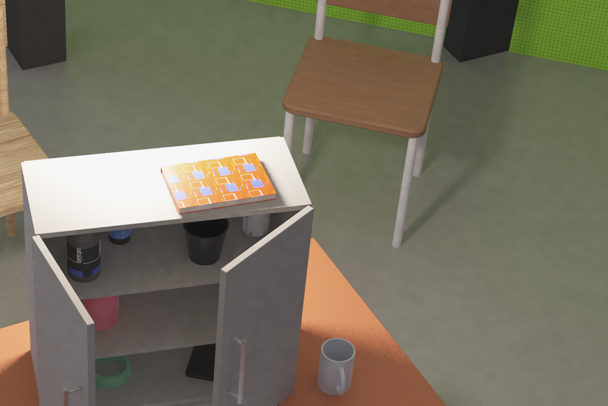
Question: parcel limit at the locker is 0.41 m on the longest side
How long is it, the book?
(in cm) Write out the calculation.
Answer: Depth ≈ 279.8 cm
Edge pixels: (168, 190), (266, 175)
Size in pixels = √((266 - 168)² + (190 - 175)²) = 99 px
Focal length ≈ 1470 px
Actual size = depth · size in pixels / focal length = 279.8 · 99 / 1470 = 18.8 cm
